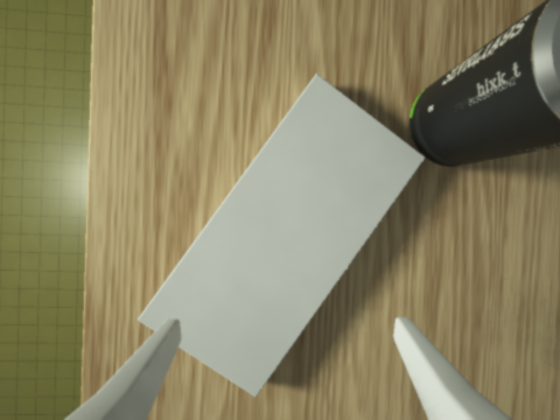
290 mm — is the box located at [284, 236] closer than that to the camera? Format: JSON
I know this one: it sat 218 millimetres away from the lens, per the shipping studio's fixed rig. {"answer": true}
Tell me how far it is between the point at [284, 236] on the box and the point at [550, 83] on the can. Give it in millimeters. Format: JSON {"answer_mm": 158}
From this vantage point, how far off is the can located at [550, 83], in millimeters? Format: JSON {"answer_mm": 120}
